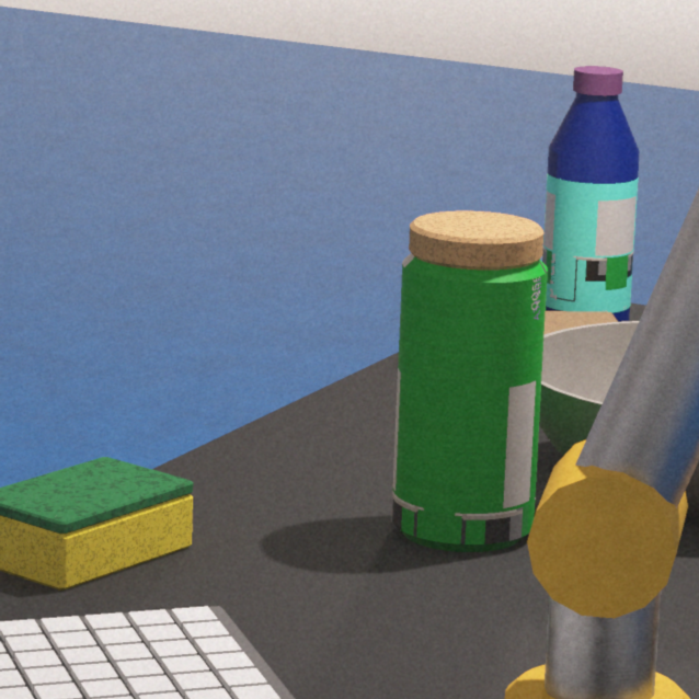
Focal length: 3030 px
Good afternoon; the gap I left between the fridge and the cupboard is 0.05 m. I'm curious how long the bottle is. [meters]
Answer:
about 0.15 m
